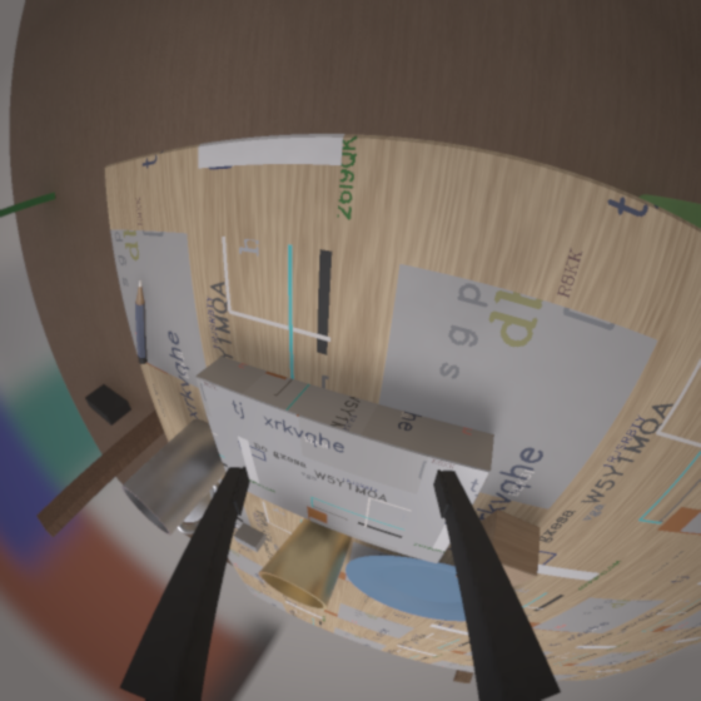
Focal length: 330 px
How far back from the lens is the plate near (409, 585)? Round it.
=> About 13 inches.
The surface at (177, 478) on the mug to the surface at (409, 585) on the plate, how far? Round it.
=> It comes to 11 inches.
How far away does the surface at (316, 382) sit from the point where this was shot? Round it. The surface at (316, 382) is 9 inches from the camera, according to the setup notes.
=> 9 inches, going by the figure you gave.
